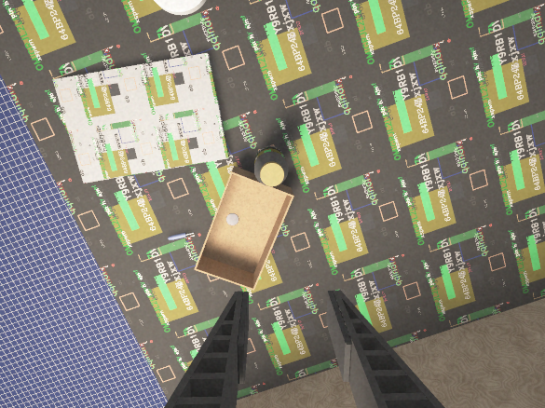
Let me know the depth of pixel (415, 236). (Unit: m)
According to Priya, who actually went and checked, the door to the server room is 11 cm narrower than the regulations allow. 0.613 metres
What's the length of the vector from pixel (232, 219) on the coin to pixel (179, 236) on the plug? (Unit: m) 0.091 metres
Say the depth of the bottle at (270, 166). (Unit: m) 0.446 metres
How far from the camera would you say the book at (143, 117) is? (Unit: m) 0.535 metres
